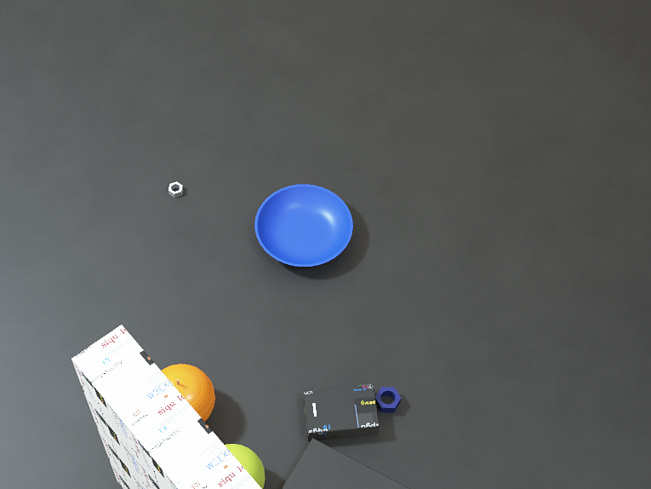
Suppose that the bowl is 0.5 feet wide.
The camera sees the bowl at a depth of 6.1 feet.
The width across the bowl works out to 0.5 feet.
